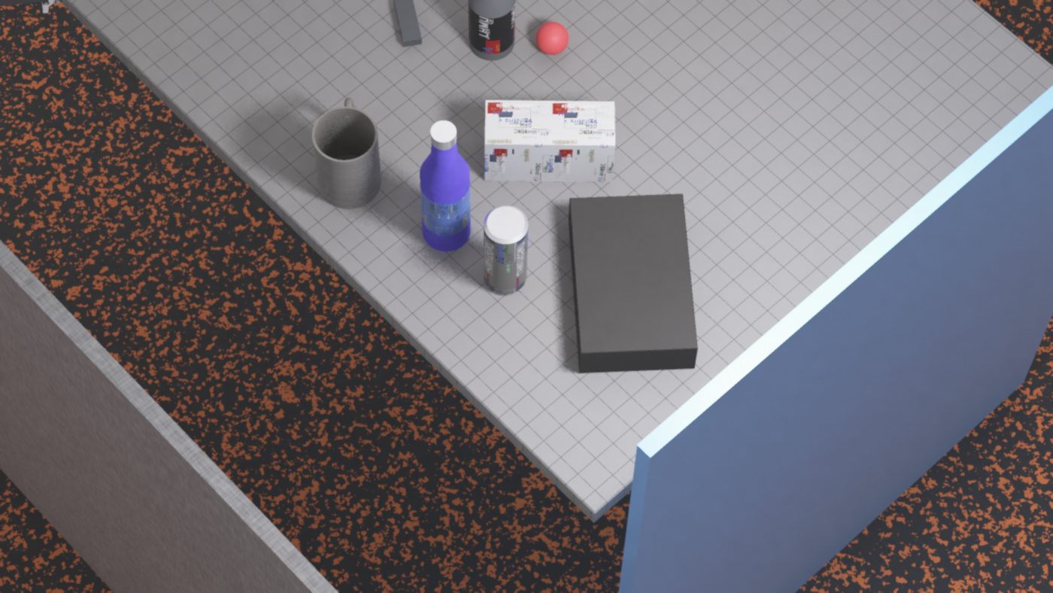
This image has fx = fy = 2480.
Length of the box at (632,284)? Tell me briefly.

Somewhere around 0.22 m.

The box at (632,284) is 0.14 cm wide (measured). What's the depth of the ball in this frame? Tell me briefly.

3.19 m or so.

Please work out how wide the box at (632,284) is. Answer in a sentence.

It looks closer to 0.14 m, so I'd double-check that 0.14 cm.

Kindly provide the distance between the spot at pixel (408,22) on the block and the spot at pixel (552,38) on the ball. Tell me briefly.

approx 0.19 m

